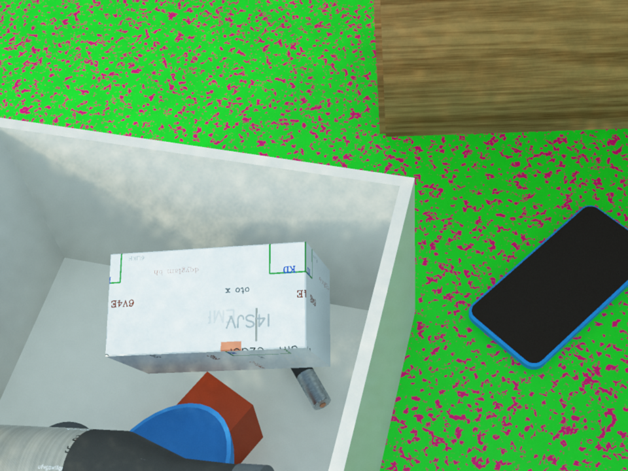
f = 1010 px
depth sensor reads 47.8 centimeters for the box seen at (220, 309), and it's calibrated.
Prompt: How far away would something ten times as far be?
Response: 478 centimeters

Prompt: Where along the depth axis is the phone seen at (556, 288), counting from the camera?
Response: 58.3 centimeters

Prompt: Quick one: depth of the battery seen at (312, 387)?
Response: 55.4 centimeters

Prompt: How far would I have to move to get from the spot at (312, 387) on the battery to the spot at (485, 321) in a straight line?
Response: 10.6 centimeters

